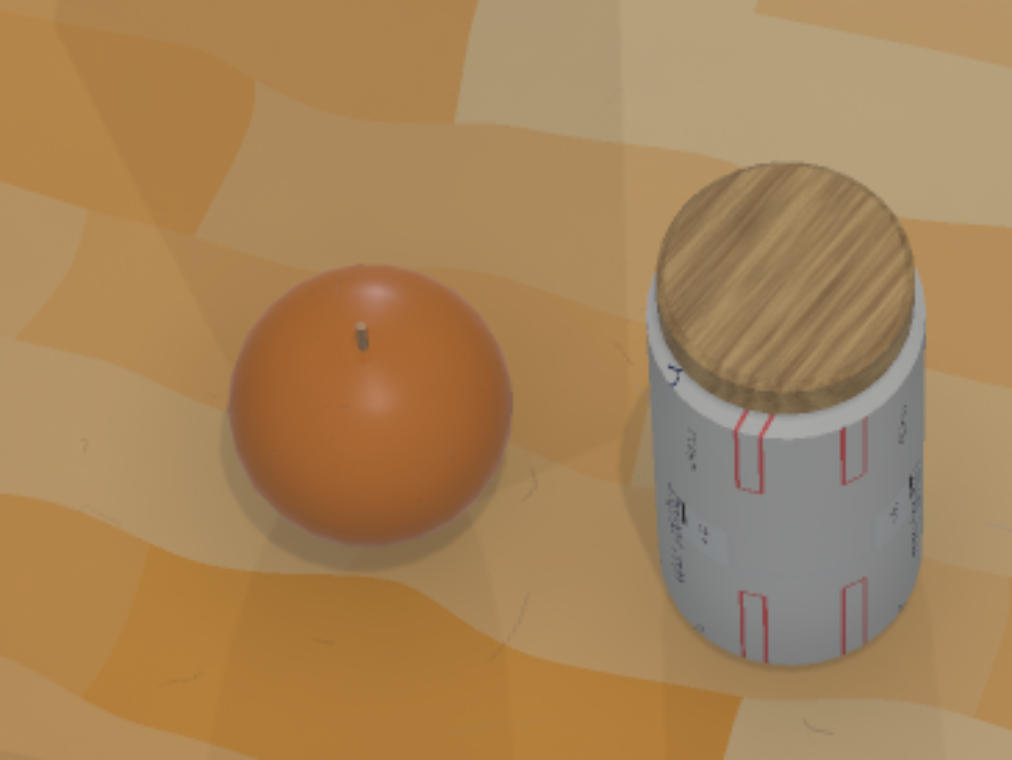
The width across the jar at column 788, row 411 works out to 0.06 metres.
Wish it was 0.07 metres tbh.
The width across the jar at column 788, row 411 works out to 0.06 metres.
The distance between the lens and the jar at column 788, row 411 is 1.69 metres.
